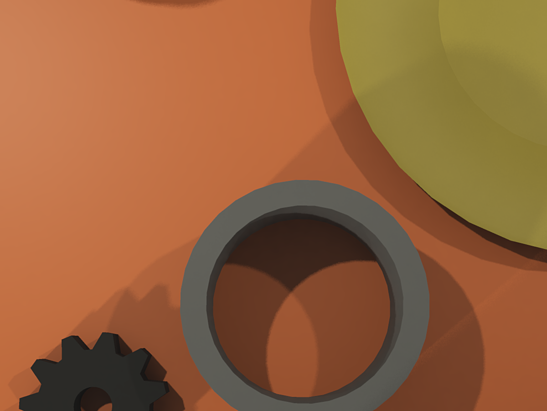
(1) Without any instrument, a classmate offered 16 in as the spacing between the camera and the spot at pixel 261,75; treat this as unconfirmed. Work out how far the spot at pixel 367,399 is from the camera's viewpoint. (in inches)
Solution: 16.3 in
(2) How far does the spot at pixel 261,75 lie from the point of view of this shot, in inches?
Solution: 18.8 in
